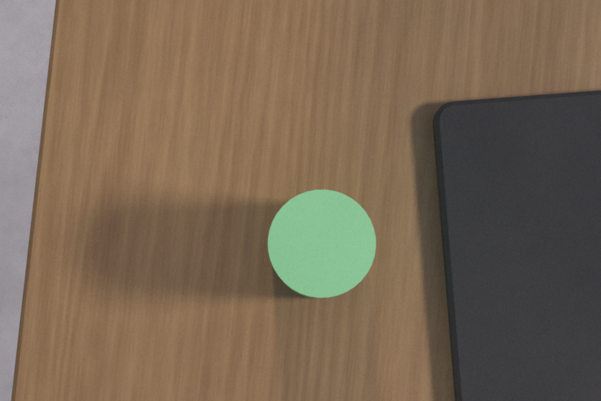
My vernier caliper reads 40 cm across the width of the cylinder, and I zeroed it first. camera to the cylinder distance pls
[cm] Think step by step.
40 cm can't be right, so I'll go by the picture.
True size ≈ 4.0 cm
Edges: (269, 254), (374, 233)
Apparent size = √((374 - 269)² + (254 - 233)²) = 107 px
Focal length ≈ 1490 px
Depth = focal length · true size / apparent size = 1490 · 4.0 / 107 = 55.7 cm
